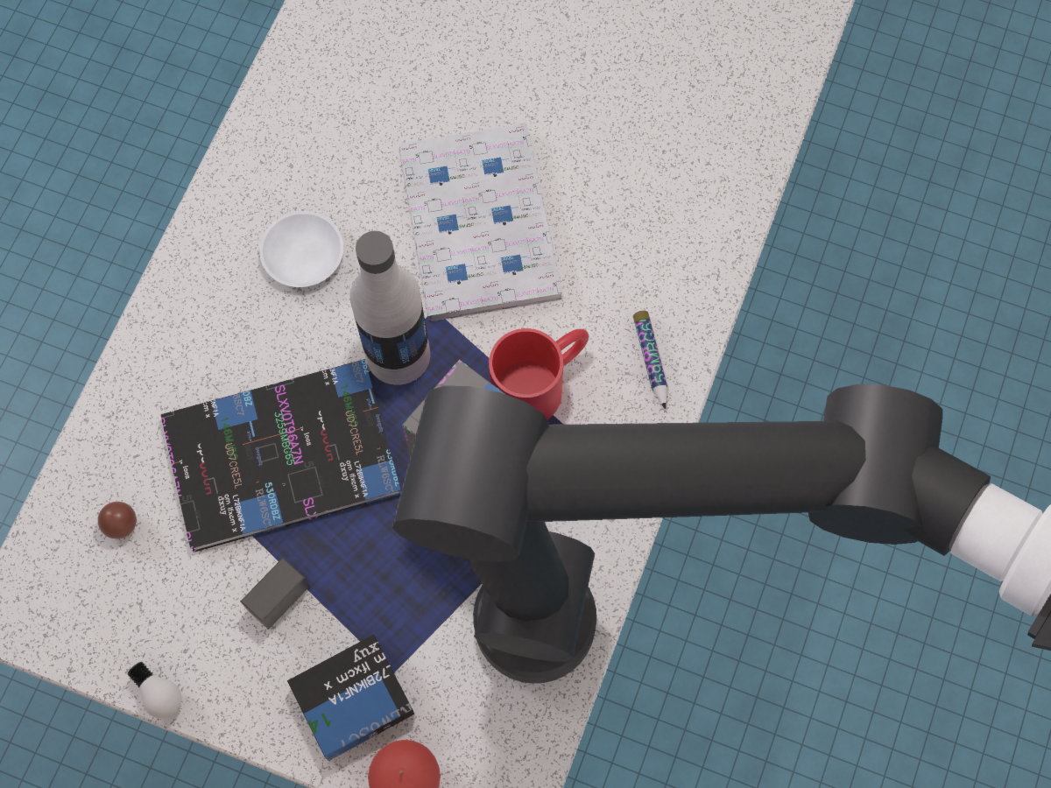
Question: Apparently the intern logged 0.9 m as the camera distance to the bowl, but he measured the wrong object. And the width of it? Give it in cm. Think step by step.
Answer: Distance: about 147.0 cm
Opposite edges: (259, 249), (342, 249)
Span in the image = 342 - 259 = 83 px
Focal length: about 1550 px
Physical span = distance * span in the image / focal length = 147.0 * 83 / 1550 = 7.9 cm
